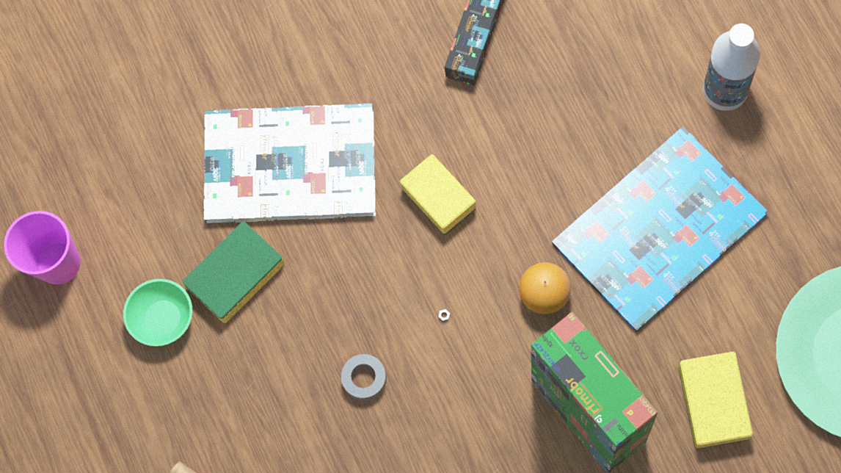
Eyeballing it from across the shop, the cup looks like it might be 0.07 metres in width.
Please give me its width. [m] 0.1 metres.
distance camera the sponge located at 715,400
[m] 2.09 metres.
